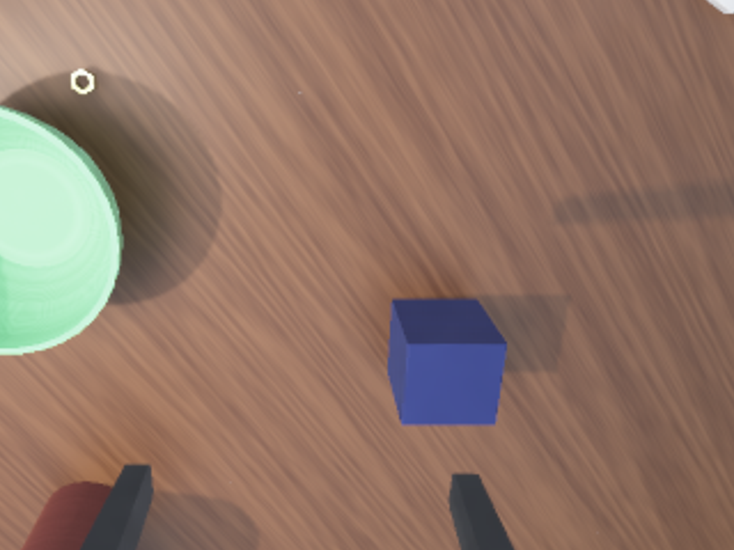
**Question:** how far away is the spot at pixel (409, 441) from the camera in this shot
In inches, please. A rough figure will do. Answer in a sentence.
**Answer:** The z-distance from the camera to the spot at pixel (409, 441) is 13 inches.

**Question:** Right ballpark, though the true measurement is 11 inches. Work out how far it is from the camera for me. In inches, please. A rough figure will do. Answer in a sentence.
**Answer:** The spot at pixel (409, 441) sits 11 inches from the camera.

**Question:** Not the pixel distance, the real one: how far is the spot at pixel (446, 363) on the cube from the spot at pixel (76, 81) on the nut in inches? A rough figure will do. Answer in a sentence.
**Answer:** Going straight from the spot at pixel (446, 363) on the cube to the spot at pixel (76, 81) on the nut covers 7 inches.

